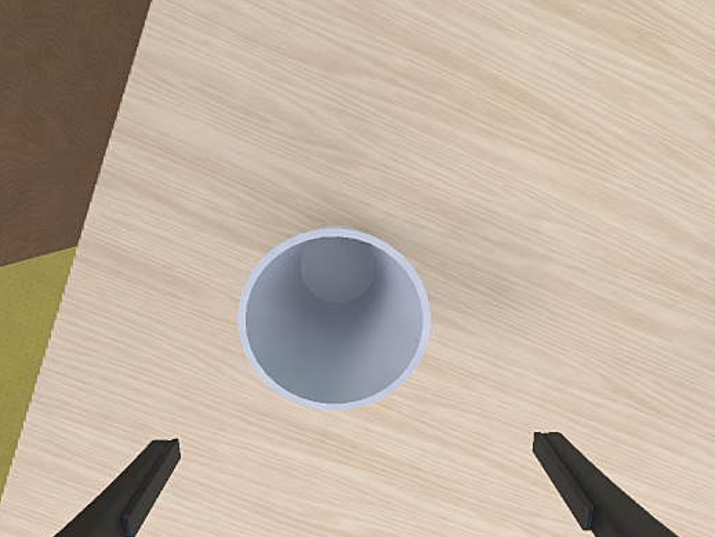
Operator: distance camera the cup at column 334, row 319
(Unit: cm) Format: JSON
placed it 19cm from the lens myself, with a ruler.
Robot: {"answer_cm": 19}
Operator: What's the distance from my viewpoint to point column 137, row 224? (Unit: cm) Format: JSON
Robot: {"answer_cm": 20}
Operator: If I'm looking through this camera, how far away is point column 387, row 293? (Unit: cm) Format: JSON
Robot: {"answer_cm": 18}
